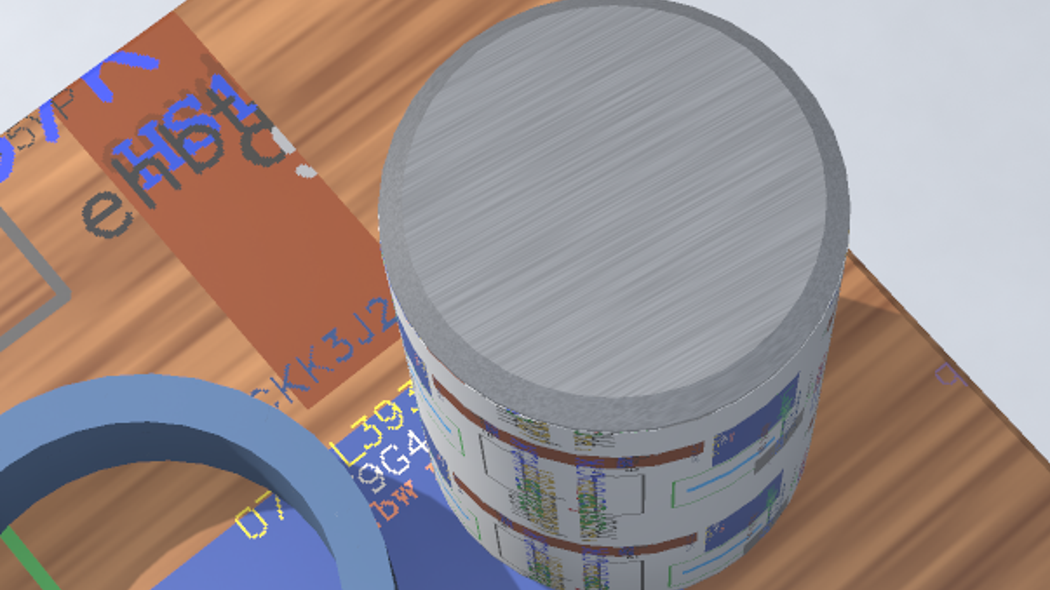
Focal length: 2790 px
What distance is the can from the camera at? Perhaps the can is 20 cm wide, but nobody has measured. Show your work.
Real size ≈ 7.2 cm
Endpoints: (405, 346), (849, 241)
Size in pixels = sqrt((849 - 405)^2 + (346 - 241)^2) = 456 px
Depth = focal length * real size / size in pixels = 2790 * 7.2 / 456 = 44.1 cm
